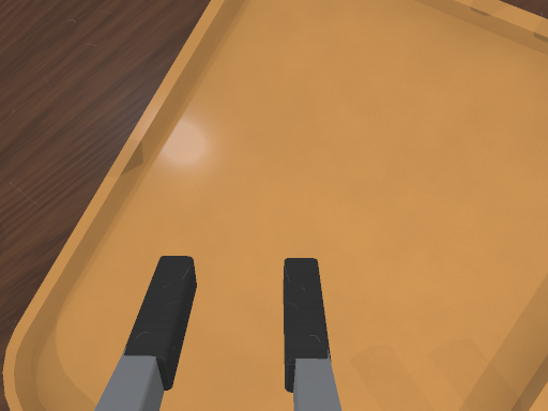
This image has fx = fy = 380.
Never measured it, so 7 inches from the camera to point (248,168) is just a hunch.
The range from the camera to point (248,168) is 8 inches.
